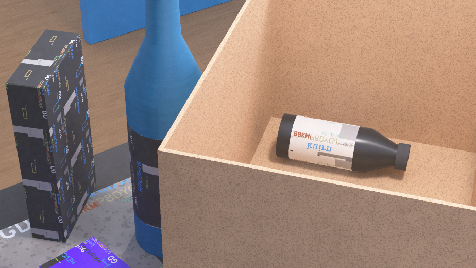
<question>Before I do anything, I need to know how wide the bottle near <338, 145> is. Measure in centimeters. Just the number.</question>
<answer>4.9</answer>
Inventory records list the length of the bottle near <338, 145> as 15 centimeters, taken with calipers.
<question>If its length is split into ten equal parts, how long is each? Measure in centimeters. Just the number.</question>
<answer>1.5</answer>
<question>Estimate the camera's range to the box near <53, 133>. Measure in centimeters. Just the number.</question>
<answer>88.1</answer>
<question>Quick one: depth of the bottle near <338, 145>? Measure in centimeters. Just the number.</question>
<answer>103</answer>
